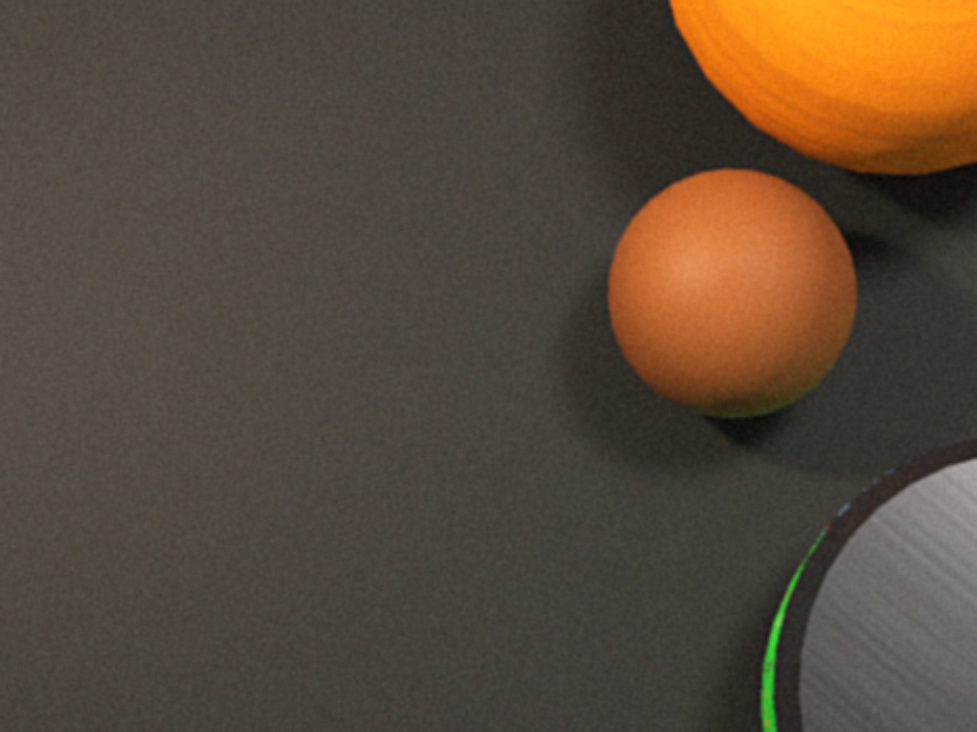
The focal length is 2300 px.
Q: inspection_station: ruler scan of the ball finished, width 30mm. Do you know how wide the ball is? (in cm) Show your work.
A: Physical size = 3.0 cm (your figure)
Answer: 3.0 cm
